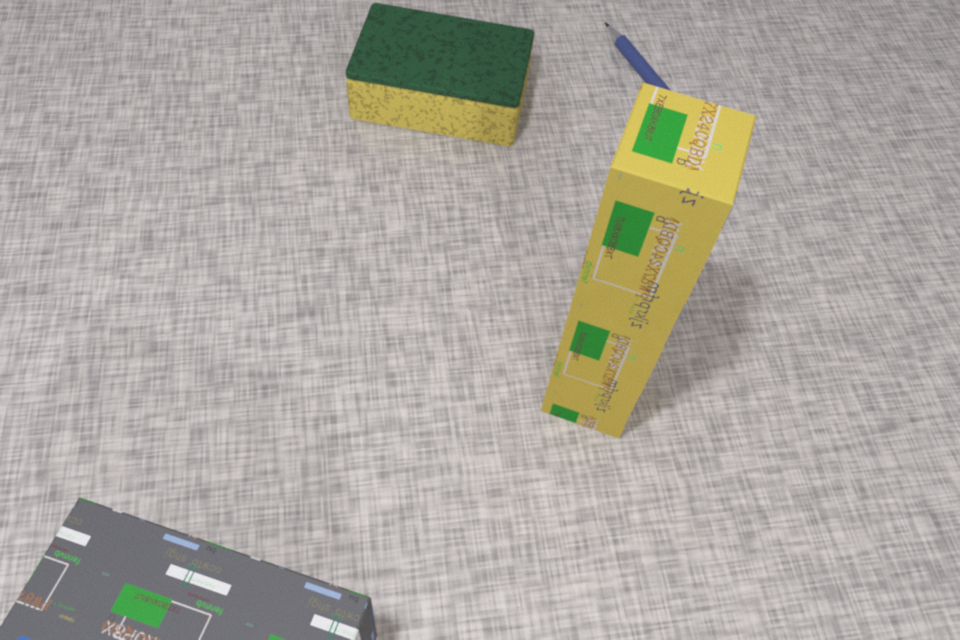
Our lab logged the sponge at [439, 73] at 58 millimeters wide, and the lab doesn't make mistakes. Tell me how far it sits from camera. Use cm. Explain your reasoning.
True size ≈ 5.8 cm (from the question)
Opposite edges: (426, 131), (447, 15)
Size in the image = √((447 − 426)² + (131 − 15)²) = 118 px
Focal length ≈ 840 px
Depth = focal length × true size ÷ size in the image = 840 × 5.8 ÷ 118 = 41.3 cm
